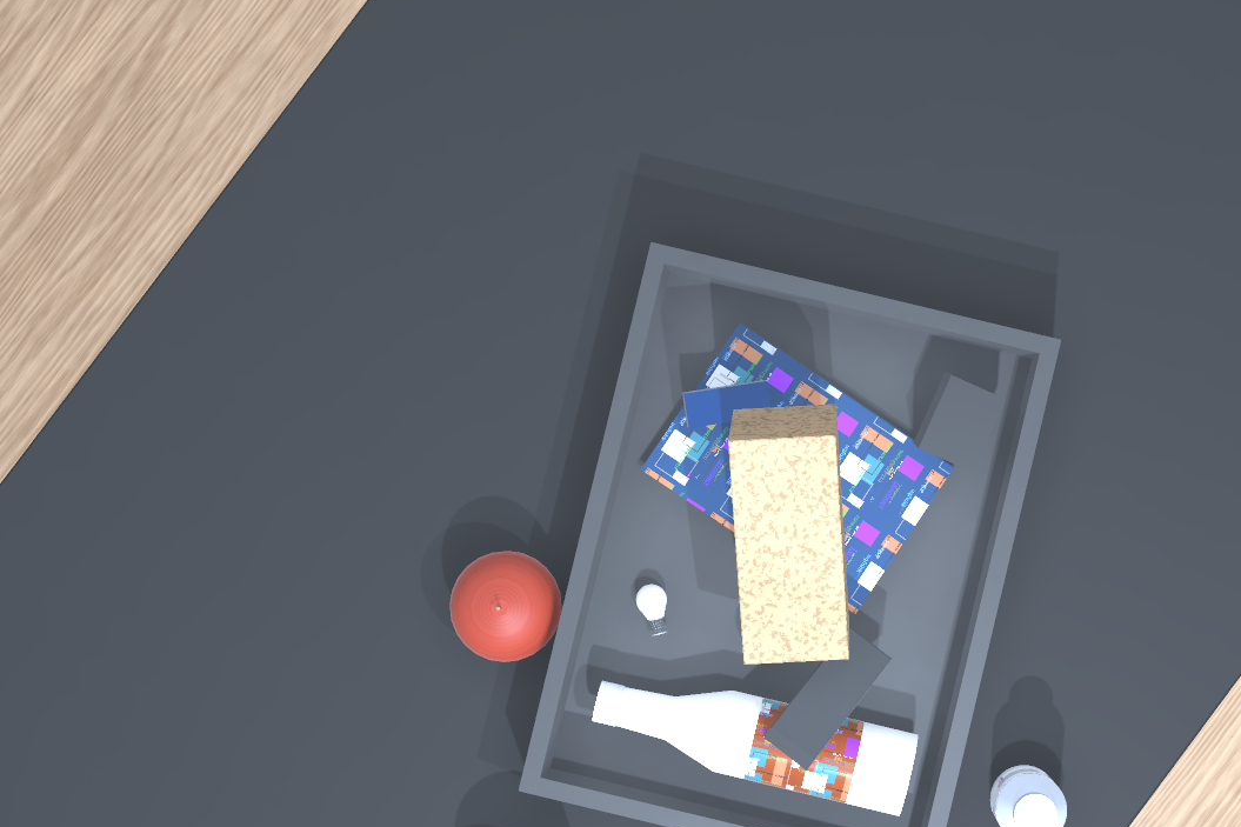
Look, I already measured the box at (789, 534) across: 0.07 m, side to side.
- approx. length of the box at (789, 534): 0.17 m
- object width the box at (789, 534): 0.07 m
